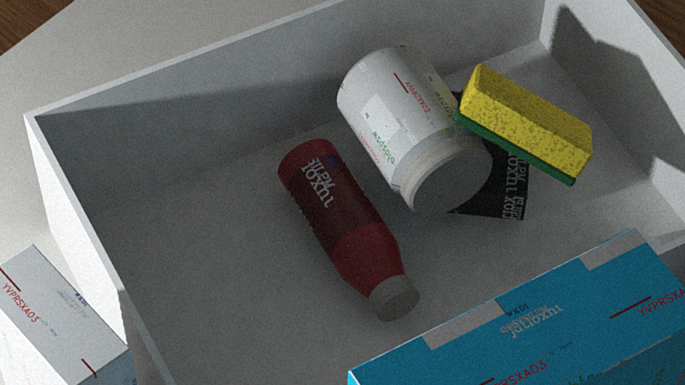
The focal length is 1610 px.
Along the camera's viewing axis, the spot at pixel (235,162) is 43 in out.
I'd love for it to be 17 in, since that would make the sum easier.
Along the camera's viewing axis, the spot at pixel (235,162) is 43 in out.
